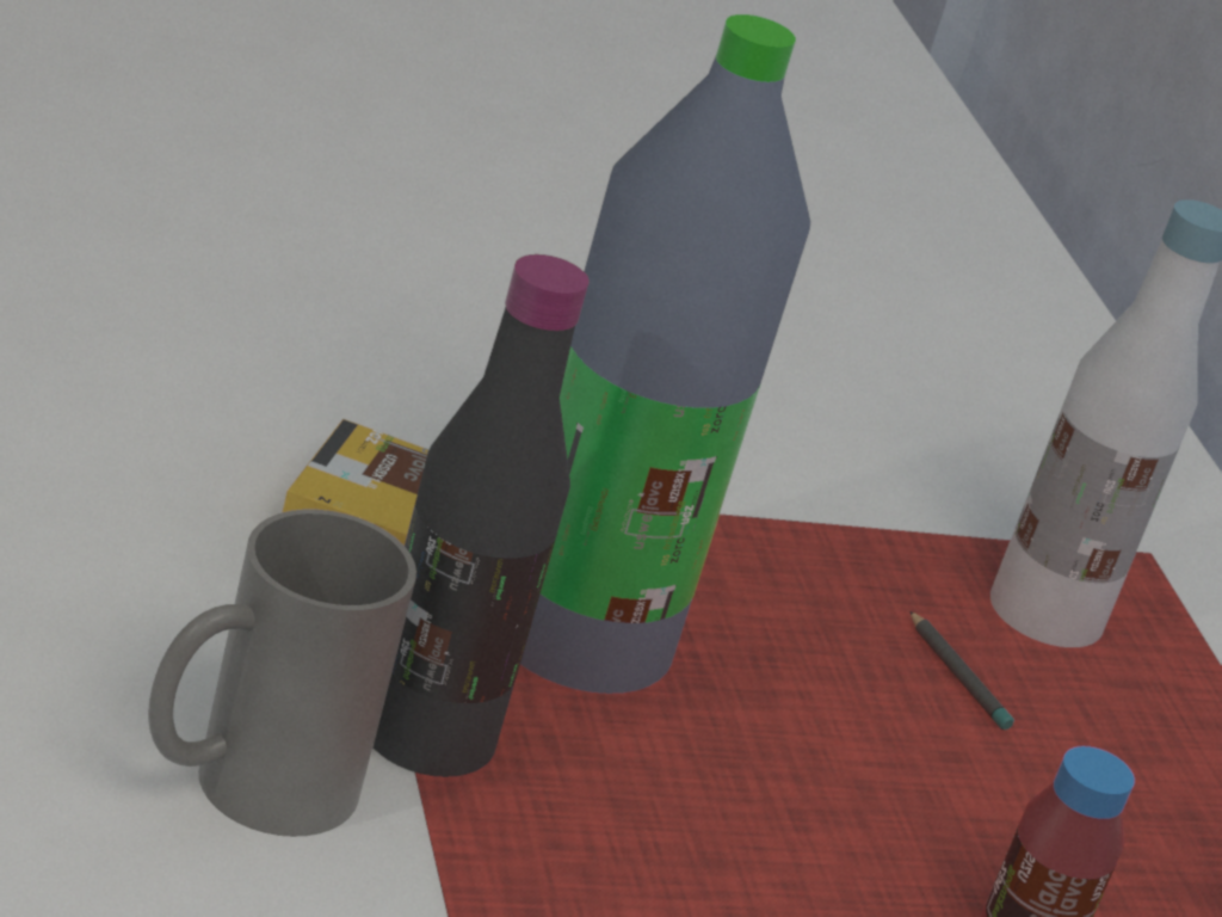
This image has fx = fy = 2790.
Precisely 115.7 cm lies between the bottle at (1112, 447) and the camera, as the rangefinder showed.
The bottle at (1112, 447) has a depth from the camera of 115.7 cm.
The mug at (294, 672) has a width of 7.9 cm.
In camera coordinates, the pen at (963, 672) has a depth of 116.1 cm.
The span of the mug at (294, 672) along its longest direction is 11.3 cm.
